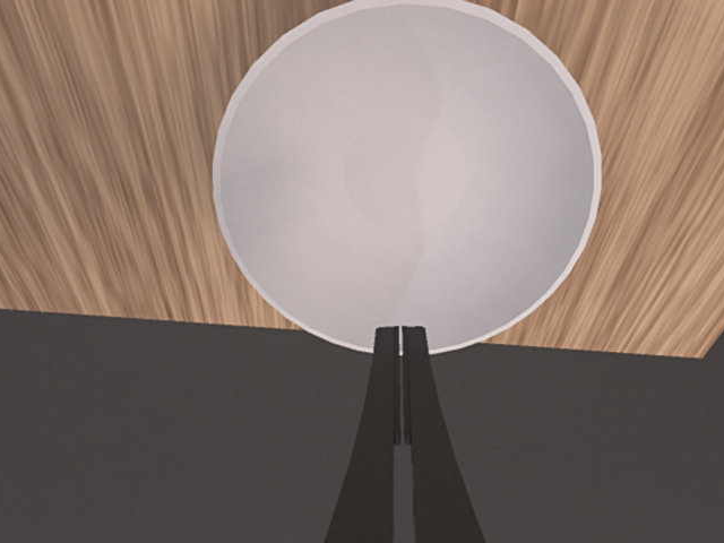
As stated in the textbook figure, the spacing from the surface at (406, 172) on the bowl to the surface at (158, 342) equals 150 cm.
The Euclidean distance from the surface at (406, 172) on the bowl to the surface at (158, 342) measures 150 cm.
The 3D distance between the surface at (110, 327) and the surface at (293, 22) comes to 155 cm.
